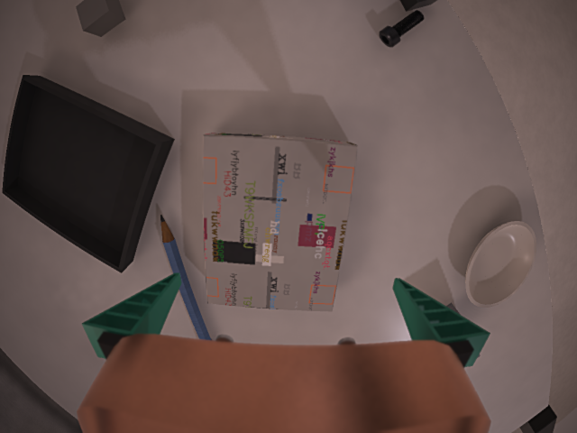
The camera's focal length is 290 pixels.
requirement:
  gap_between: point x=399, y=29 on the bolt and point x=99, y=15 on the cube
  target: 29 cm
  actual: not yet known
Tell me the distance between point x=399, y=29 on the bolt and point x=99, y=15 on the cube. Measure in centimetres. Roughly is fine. 18 cm.
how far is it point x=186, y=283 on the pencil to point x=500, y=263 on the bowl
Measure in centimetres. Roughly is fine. 25 cm.
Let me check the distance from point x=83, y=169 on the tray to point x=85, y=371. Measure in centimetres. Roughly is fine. 24 cm.
